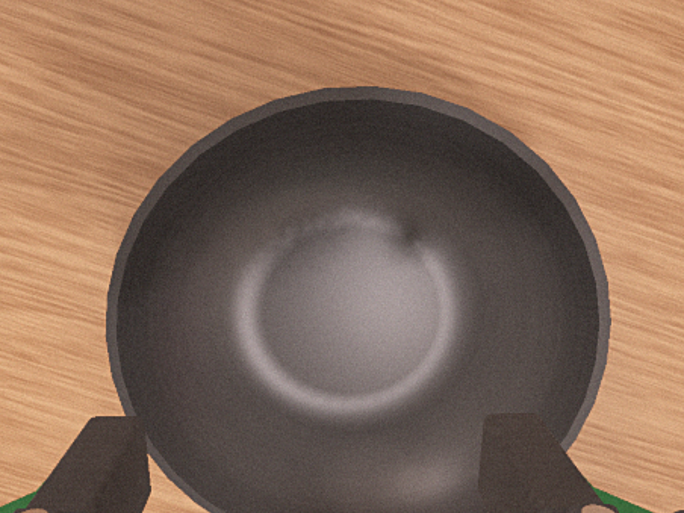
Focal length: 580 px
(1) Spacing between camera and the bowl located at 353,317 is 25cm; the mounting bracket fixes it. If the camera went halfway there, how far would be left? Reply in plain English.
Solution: It works out to 12.5cm.
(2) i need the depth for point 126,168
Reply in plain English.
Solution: The camera is 23.8cm from point 126,168.
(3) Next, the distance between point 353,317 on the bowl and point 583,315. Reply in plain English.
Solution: I get 9.1cm.
